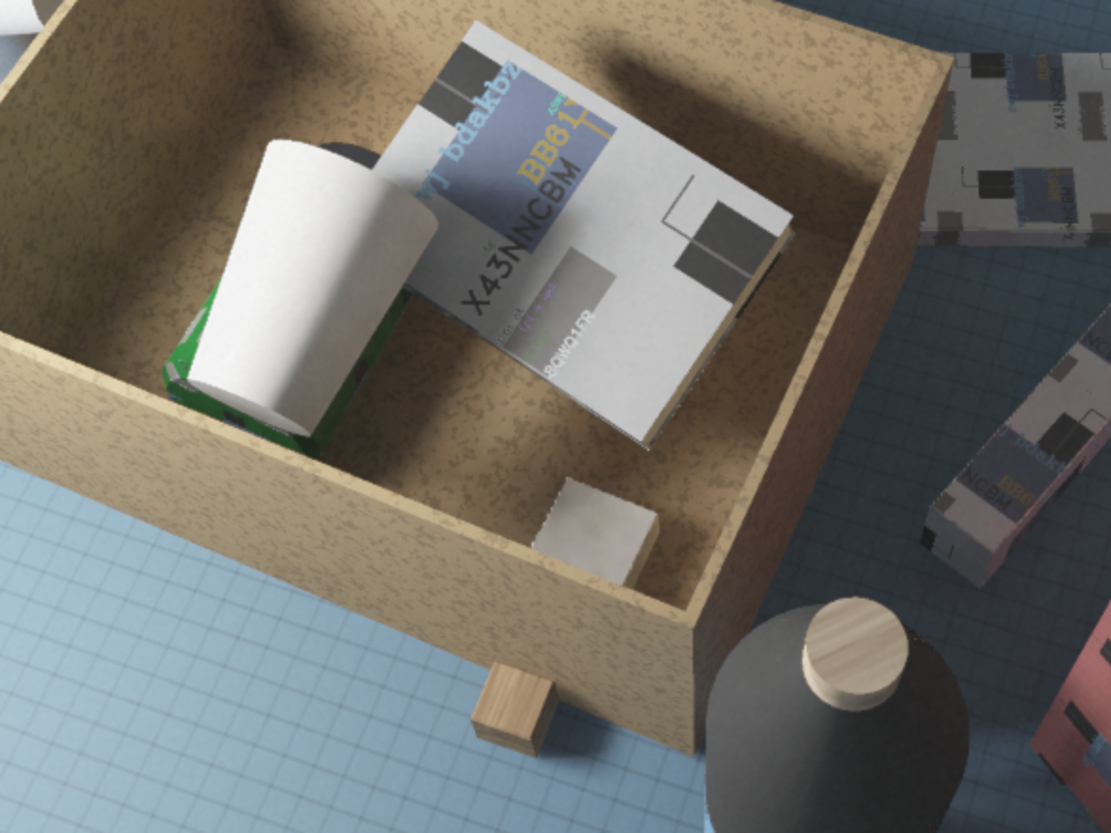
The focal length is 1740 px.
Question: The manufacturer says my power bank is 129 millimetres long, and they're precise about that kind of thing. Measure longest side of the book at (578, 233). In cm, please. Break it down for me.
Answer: Distance ≈ 81.8 cm
Edge pixels: (405, 124), (725, 336)
Size in pixels = √((725 − 405)² + (336 − 124)²) = 384 px
Actual size = distance × size in pixels / focal length = 81.8 × 384 / 1740 = 18.1 cm
